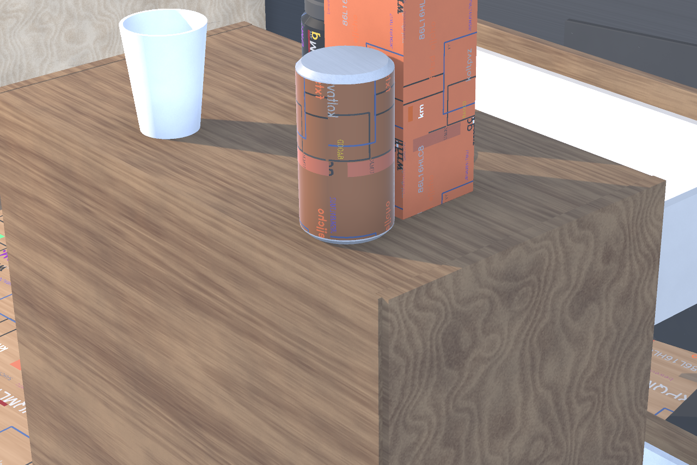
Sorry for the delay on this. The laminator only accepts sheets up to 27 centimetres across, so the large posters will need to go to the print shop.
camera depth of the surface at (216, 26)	263.2 centimetres
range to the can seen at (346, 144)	102.9 centimetres
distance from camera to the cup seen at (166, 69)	120.6 centimetres
